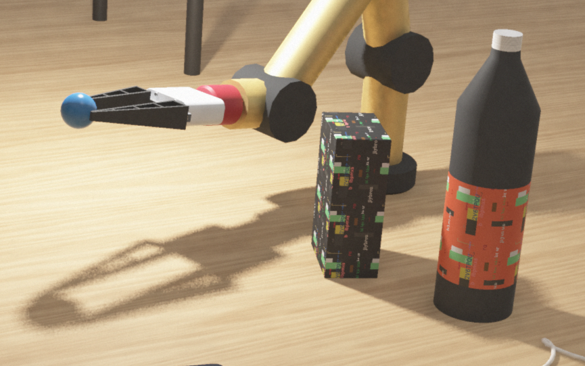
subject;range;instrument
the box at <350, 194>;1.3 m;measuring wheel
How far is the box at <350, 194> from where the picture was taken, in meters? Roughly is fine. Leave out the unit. 1.3
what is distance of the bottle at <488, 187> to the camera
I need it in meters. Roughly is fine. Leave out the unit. 1.2
